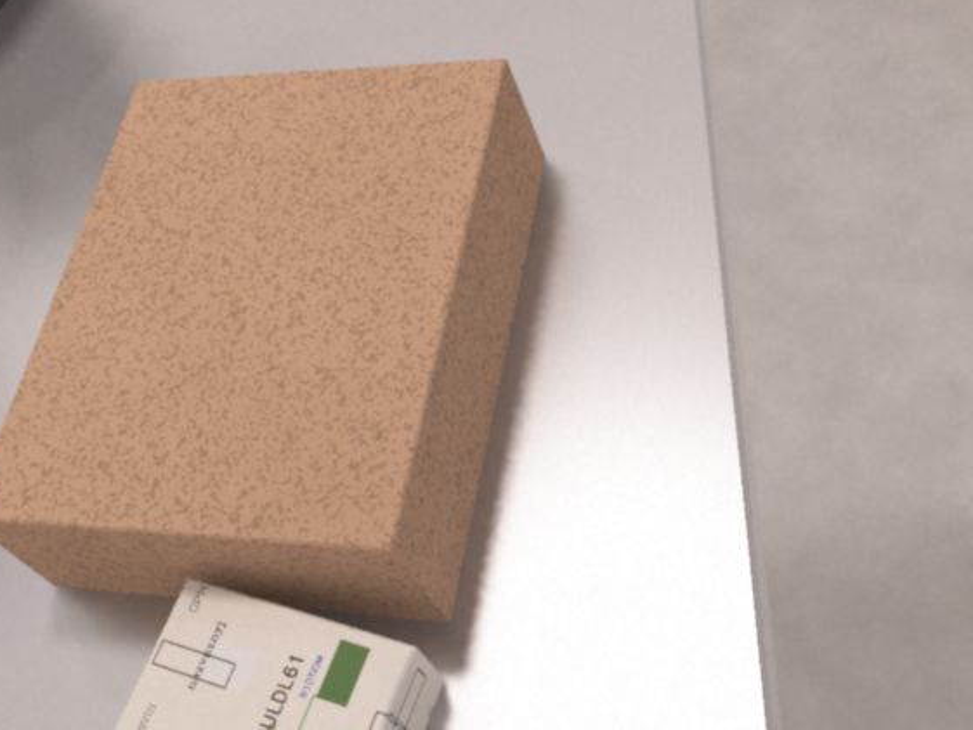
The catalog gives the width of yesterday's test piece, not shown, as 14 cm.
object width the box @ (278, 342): 14.6 cm.
